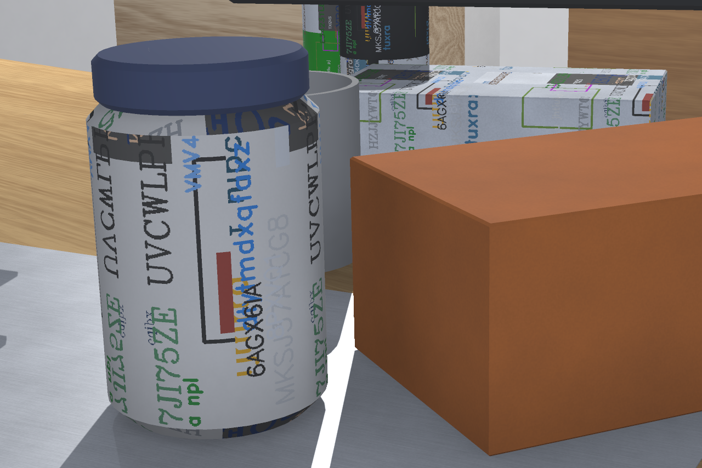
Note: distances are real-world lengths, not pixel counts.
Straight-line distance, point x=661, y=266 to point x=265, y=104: 13 cm.
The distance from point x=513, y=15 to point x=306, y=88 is 364.4 cm.
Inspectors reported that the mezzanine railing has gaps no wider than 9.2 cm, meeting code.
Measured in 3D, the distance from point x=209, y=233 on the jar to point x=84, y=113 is 61.2 cm.
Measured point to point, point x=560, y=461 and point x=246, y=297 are 10.6 cm apart.
